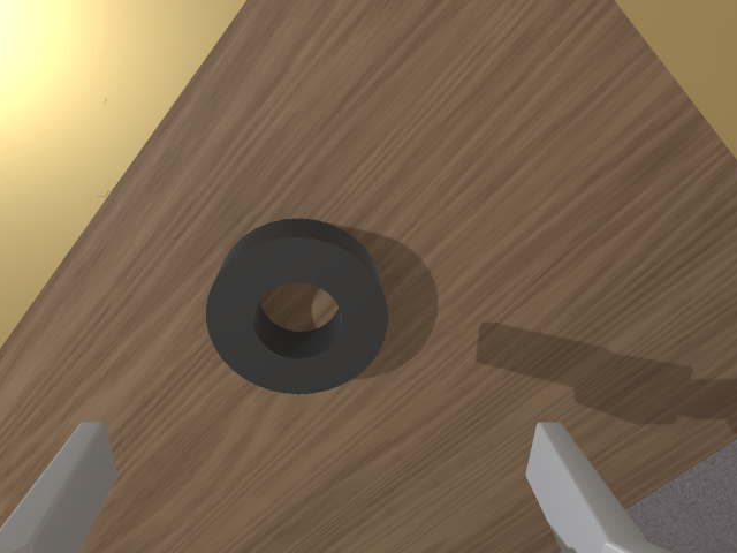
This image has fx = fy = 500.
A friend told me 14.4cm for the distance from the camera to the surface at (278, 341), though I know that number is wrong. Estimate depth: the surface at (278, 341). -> 19.2cm
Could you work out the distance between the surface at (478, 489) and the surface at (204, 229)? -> 18.1cm
